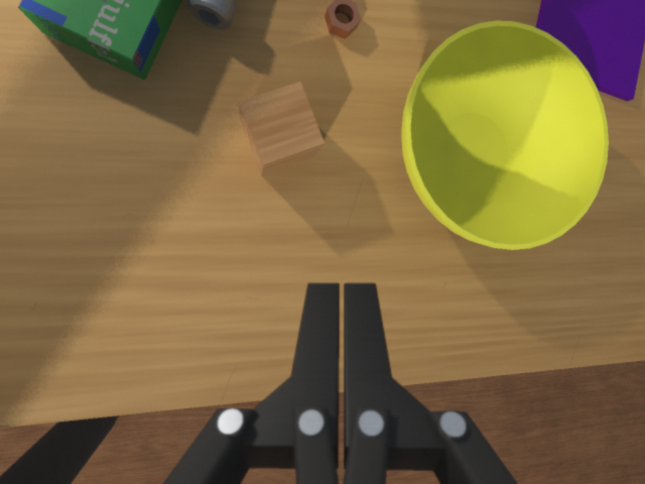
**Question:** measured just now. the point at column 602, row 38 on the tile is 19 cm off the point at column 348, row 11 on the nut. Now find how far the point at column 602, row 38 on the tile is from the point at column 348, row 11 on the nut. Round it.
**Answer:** 19 cm

